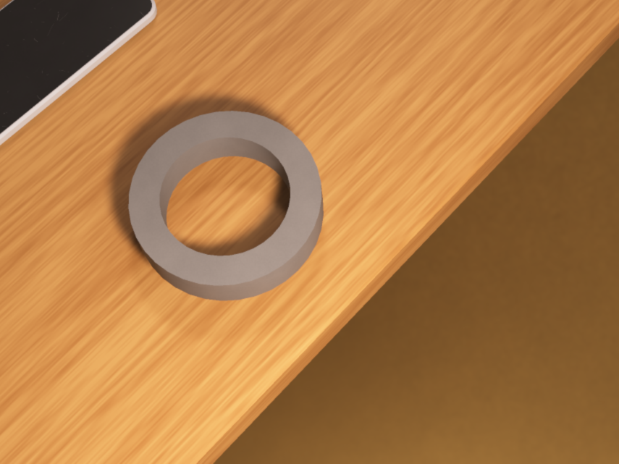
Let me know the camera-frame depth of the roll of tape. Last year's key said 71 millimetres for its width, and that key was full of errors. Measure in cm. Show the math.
Actual size ≈ 11.0 cm
Edges: (138, 241), (317, 169)
Size in the image = √((317 − 138)² + (241 − 169)²) = 193 px
Focal length ≈ 1170 px
Depth = focal length × actual size / size in the image = 1170 × 11.0 / 193 = 66.7 cm
